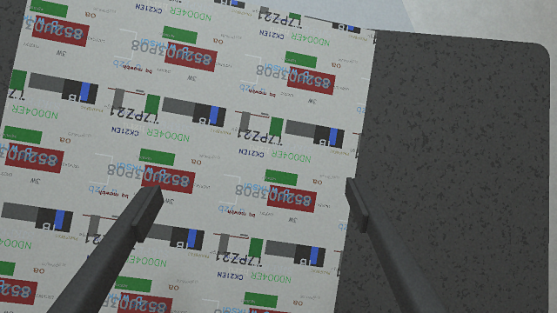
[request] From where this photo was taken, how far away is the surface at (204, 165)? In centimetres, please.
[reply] About 17.2 cm.
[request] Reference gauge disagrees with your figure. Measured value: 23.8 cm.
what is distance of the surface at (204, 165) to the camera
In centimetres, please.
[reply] 23.8 cm, as you mentioned.
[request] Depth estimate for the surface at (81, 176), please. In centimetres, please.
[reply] 22.8 cm from the camera.
